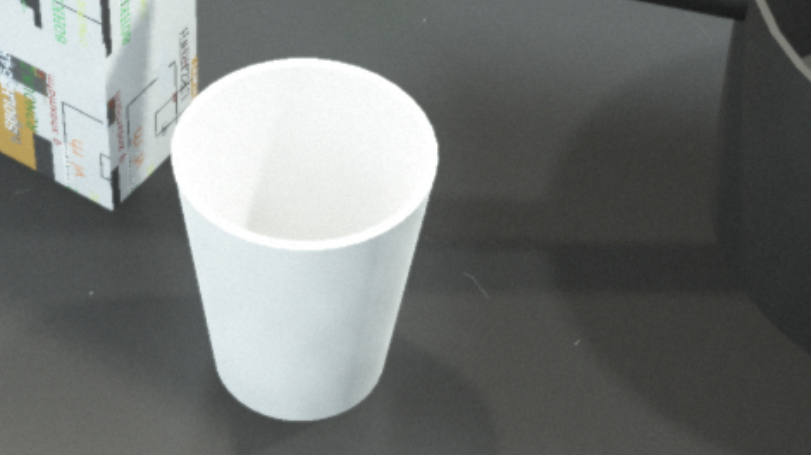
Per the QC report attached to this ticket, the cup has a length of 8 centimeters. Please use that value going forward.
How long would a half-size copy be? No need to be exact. 4 centimeters
